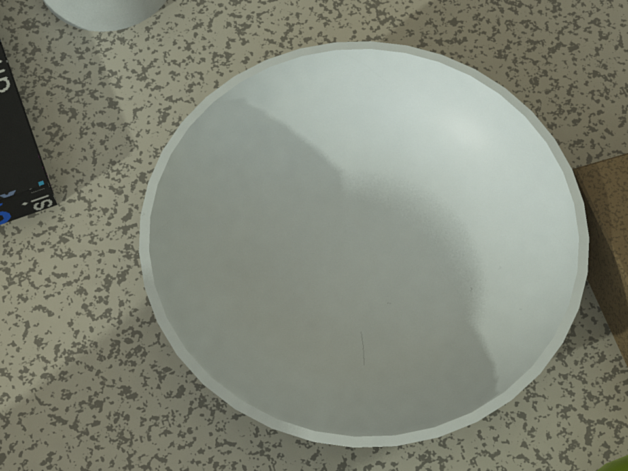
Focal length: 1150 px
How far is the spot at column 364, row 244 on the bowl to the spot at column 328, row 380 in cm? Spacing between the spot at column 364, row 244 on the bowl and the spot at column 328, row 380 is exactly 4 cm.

4 cm

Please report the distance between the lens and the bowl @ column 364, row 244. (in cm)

About 30.8 cm

